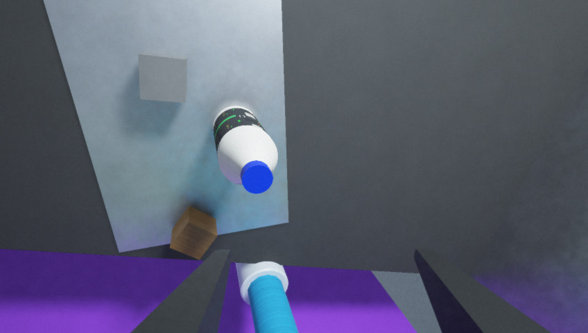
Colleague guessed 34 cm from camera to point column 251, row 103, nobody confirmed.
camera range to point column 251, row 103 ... 45.6 cm
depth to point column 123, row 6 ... 37 cm
